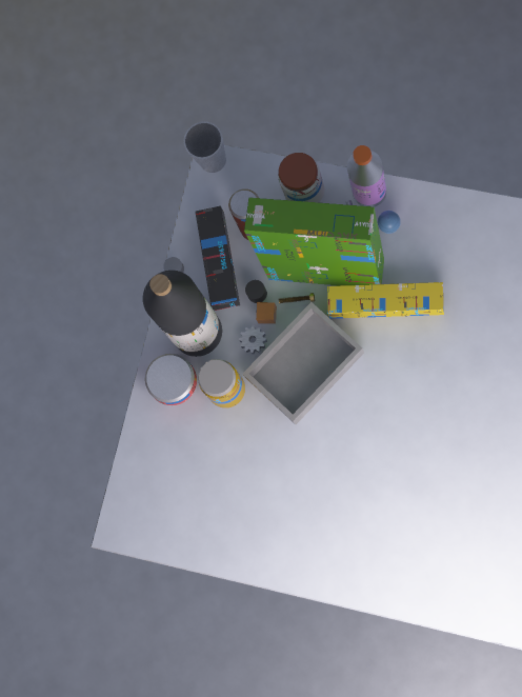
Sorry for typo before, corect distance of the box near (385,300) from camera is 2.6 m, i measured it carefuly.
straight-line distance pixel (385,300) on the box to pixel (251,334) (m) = 0.3
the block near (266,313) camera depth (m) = 2.6
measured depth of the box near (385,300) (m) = 2.6
